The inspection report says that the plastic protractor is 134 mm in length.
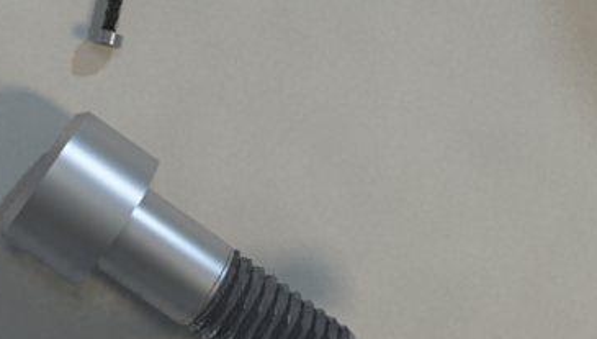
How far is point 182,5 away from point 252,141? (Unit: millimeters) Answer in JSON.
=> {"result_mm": 28}
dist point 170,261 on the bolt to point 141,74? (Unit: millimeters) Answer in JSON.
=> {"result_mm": 36}
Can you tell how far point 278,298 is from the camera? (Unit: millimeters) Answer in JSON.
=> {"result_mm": 151}
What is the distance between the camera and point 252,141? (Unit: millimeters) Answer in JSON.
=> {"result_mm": 163}
